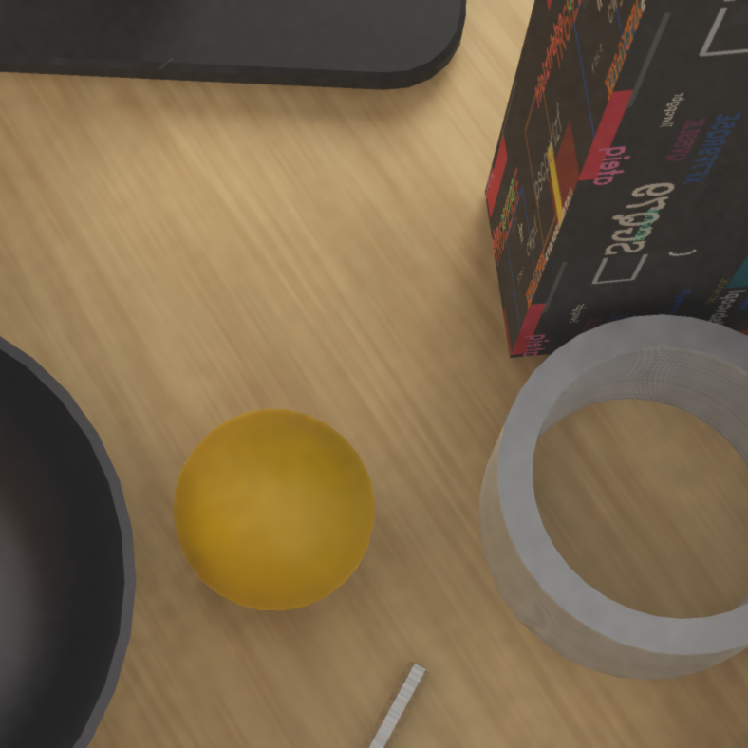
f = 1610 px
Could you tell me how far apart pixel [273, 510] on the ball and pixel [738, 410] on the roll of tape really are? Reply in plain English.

roughly 14.3cm

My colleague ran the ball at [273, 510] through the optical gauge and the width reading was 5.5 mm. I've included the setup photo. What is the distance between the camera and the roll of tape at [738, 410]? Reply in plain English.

Roughly 46.7cm from the viewpoint.

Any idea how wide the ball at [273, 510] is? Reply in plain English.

I think there's been a mix-up: it looks like 5.5cm, not 5.5 mm.

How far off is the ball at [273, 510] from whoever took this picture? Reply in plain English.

Approximately 42.6cm.

